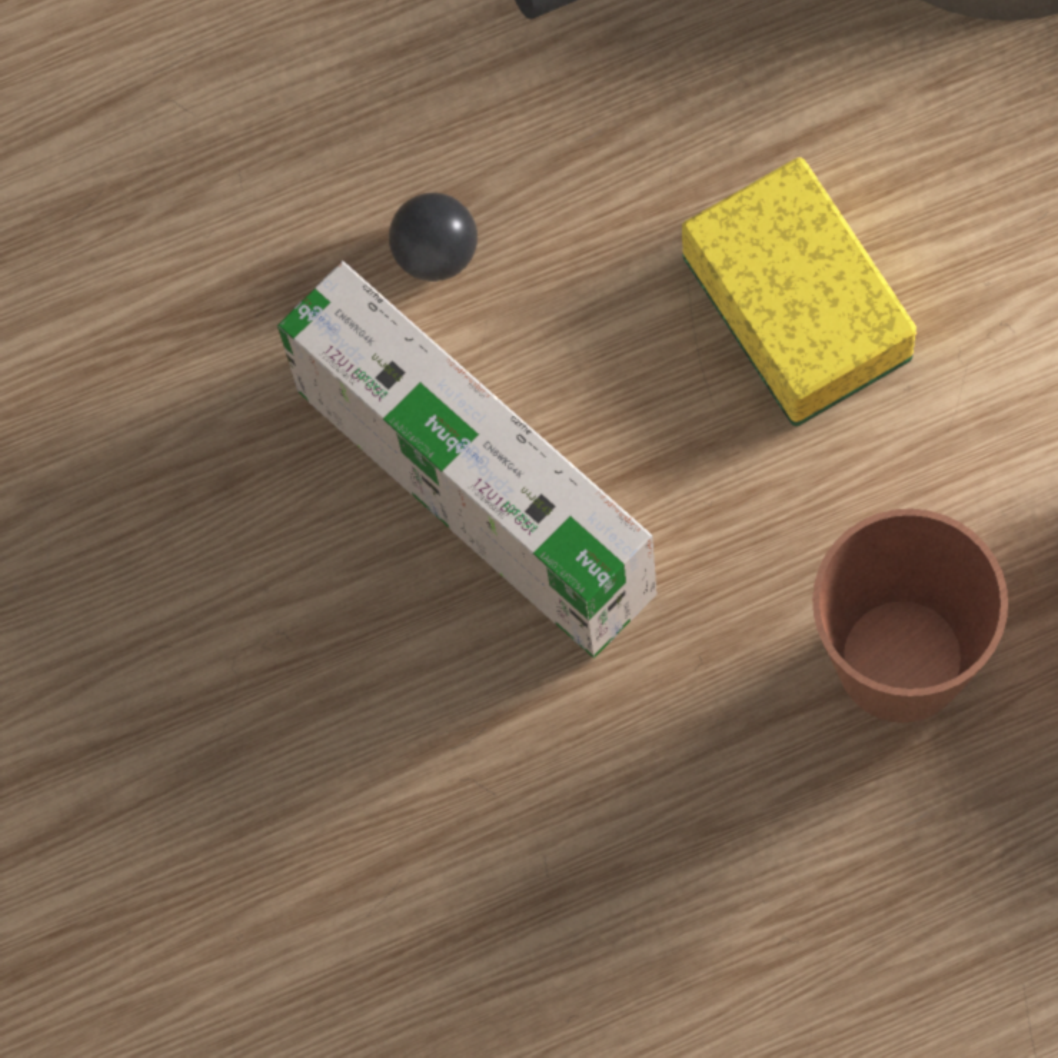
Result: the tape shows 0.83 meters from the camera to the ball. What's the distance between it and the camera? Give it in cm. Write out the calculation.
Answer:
Depth ≈ 83.0 cm, as given
So the depth is 83.0 cm.
